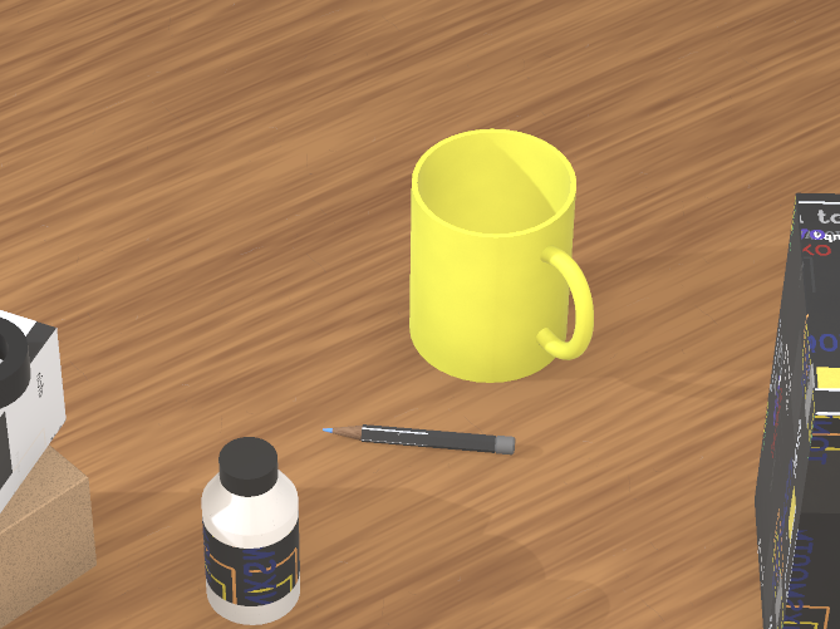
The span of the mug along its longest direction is 14 cm.
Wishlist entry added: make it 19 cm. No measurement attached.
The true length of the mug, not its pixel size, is 14 cm.
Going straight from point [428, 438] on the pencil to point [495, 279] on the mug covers 10 cm.
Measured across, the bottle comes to 5 cm.
